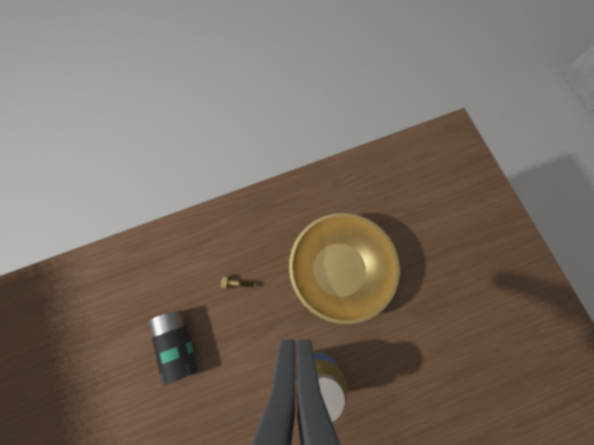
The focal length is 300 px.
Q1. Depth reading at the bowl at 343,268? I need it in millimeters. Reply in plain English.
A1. The depth of the bowl at 343,268 is 328 millimeters.

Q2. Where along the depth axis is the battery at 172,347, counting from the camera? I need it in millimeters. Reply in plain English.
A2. Along the camera's viewing axis, the battery at 172,347 is 284 millimeters out.

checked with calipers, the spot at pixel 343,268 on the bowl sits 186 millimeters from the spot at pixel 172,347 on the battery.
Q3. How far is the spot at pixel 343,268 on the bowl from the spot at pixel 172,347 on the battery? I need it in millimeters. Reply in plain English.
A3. Going straight from the spot at pixel 343,268 on the bowl to the spot at pixel 172,347 on the battery covers 186 millimeters.

